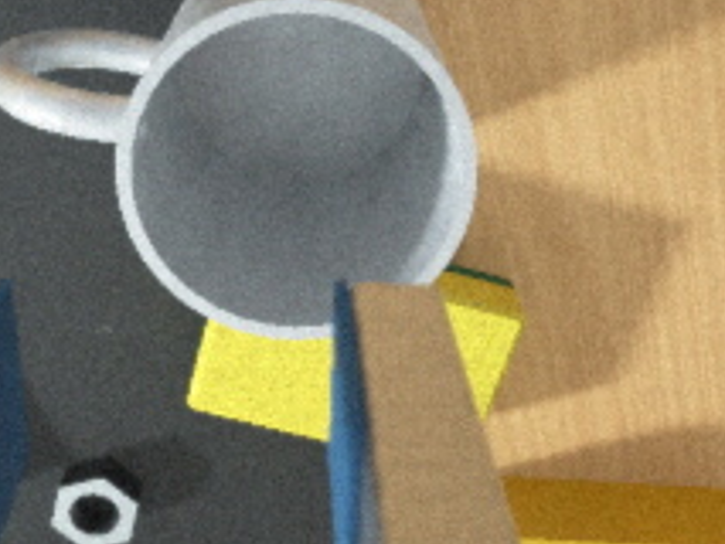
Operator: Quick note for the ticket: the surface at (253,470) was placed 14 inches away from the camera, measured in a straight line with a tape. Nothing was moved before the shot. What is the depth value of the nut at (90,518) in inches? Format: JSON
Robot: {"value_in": 14}
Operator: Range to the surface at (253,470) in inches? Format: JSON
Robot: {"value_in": 14}
